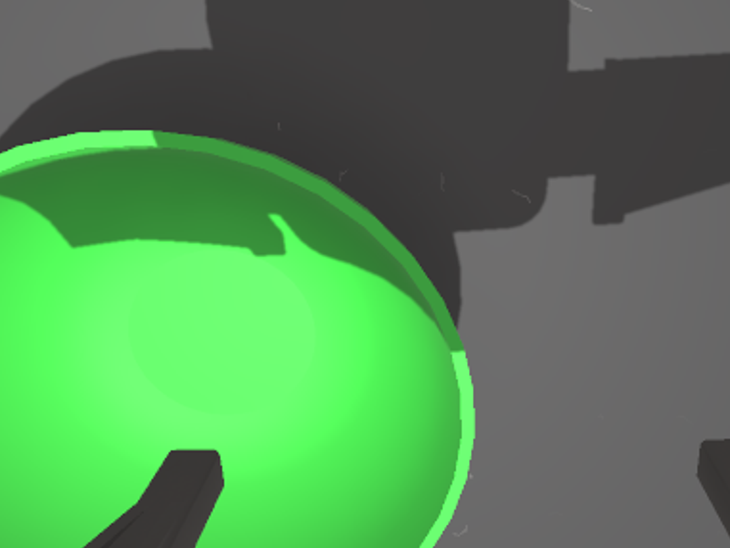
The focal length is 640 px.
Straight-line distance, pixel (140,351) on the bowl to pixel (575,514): 15.7 centimetres.
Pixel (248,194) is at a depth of 17.4 centimetres.
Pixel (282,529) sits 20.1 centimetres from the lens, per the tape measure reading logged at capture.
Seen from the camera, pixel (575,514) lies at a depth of 22.9 centimetres.
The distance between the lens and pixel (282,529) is 20.1 centimetres.
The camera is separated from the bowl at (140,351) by 20.5 centimetres.
